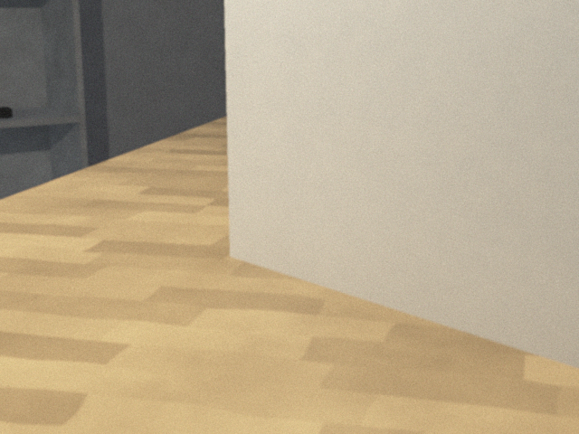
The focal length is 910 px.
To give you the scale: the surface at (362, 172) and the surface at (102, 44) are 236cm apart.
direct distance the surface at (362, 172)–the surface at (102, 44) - 236cm
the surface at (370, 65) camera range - 33cm
